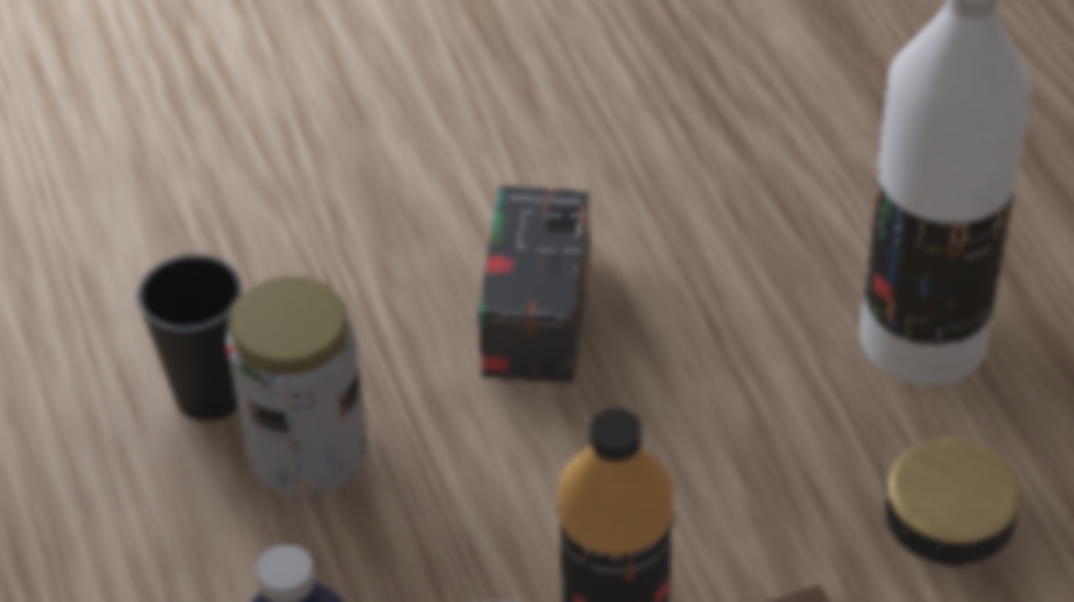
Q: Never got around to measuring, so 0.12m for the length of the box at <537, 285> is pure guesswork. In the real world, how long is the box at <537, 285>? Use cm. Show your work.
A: Distance: about 168.5 cm
Edge pixels: (521, 380), (545, 189)
Size in the image = sqrt((545 - 521)^2 + (380 - 189)^2) = 193 px
Focal length: about 2490 px
True size = distance * size in the image / focal length = 168.5 * 193 / 2490 = 13.1 cm
